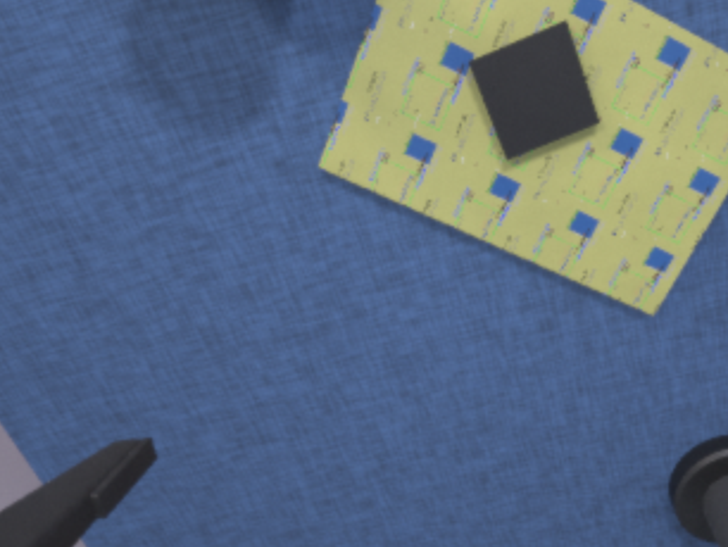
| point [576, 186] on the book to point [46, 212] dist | 32.7 centimeters |
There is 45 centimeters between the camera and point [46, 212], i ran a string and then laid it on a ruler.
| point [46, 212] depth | 45 centimeters |
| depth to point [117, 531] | 53.4 centimeters |
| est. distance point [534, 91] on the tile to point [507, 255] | 10.4 centimeters |
